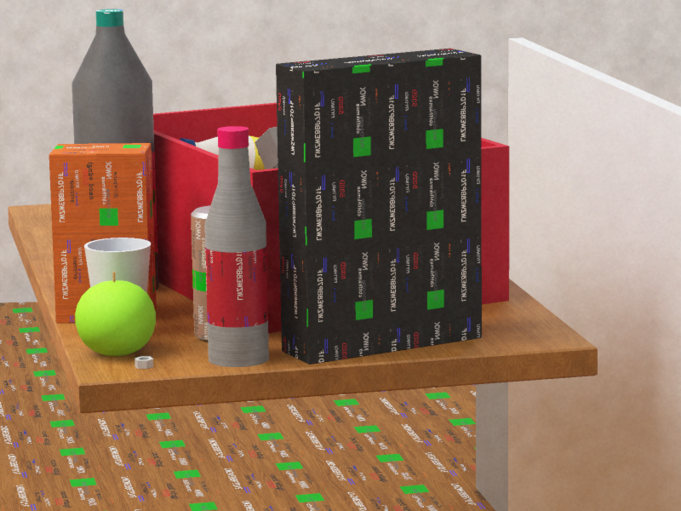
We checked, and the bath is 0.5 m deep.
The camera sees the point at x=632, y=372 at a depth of 2.8 m.
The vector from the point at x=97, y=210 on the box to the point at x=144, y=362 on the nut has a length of 0.2 m.
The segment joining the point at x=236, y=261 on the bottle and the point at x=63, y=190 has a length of 0.3 m.
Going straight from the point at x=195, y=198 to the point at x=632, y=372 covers 0.6 m.
